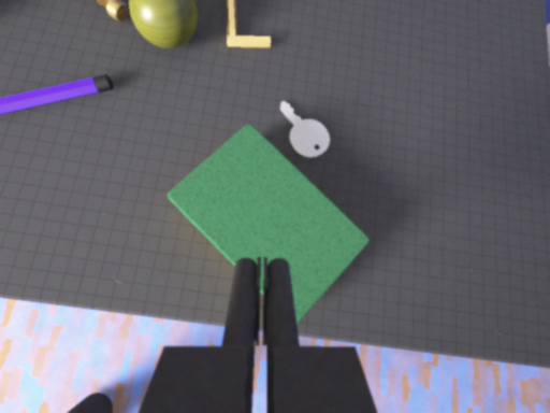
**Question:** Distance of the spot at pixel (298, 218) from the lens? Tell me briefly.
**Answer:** Estimated at 16.4 cm.

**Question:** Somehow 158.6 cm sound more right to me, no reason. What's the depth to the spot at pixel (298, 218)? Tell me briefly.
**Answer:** 16.4 cm, roughly.

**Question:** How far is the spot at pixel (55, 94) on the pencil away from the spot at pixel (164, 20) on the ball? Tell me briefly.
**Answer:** Looks like 8 cm.

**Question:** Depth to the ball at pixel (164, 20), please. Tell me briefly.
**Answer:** Close to 17.5 cm.

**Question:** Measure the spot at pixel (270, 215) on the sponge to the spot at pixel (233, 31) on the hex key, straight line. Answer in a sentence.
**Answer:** I get 13.4 cm.

